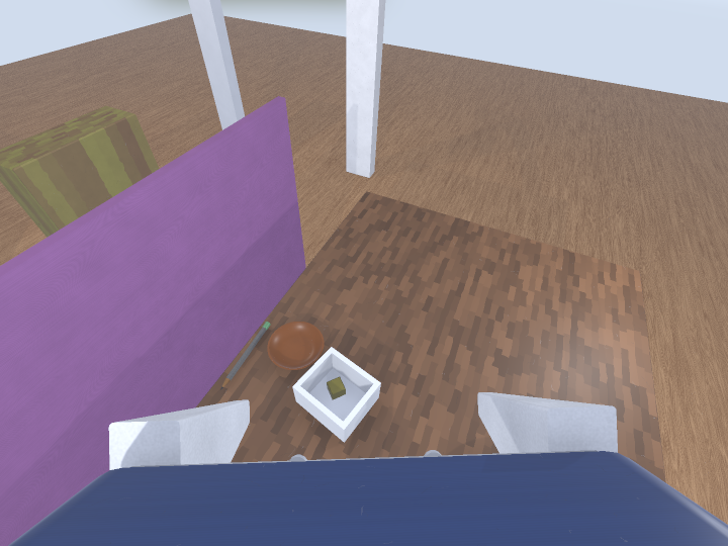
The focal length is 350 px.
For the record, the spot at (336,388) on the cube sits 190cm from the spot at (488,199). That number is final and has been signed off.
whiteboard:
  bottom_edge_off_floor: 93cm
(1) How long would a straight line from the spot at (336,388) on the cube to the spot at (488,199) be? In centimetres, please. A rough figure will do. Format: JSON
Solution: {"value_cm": 190}
